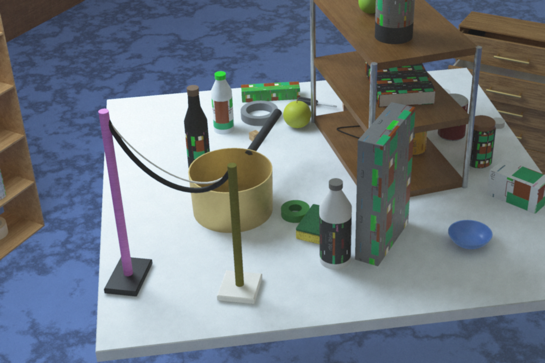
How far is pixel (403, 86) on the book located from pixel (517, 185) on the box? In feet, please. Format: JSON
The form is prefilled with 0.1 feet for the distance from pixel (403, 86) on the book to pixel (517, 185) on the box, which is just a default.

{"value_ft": 1.2}

